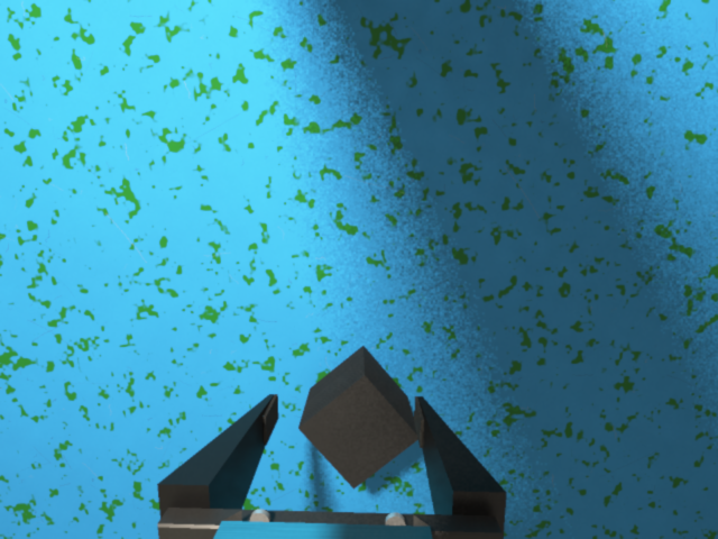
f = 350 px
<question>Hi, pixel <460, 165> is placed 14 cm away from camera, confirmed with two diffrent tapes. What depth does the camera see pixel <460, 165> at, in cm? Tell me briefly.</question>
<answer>The range from the camera to pixel <460, 165> is 14 cm.</answer>
